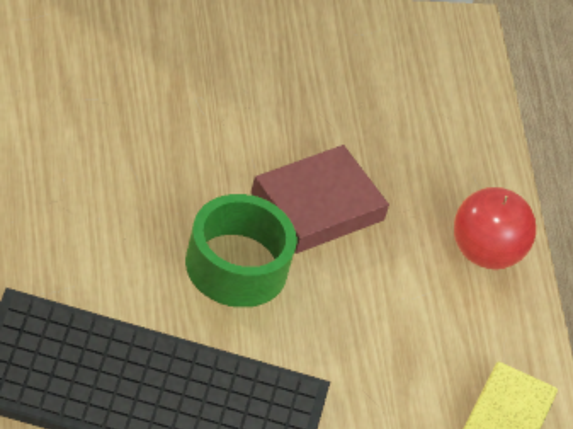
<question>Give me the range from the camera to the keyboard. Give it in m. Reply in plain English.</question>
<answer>Approximately 2.49 metres.</answer>
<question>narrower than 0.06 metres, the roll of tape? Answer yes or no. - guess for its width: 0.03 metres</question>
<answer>No.</answer>
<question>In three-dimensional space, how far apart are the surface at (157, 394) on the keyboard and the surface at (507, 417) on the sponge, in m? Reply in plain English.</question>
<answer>About 0.32 metres apart.</answer>
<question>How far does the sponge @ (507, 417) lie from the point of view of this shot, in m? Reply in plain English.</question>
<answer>Depth: 2.56 metres.</answer>
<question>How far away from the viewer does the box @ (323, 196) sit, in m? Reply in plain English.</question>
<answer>Its depth is about 2.66 metres.</answer>
